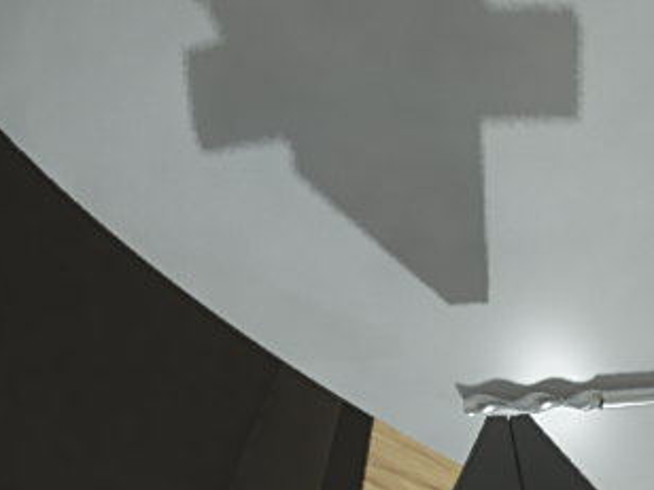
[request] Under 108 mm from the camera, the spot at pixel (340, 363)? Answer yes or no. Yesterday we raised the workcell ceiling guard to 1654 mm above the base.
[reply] no
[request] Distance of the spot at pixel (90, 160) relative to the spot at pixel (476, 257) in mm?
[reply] In the real scene, the spot at pixel (476, 257) and the spot at pixel (90, 160) are separated by 116 mm, point to point.
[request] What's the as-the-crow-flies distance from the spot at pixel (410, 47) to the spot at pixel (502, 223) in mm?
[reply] The distance from the spot at pixel (410, 47) to the spot at pixel (502, 223) is 48 mm.
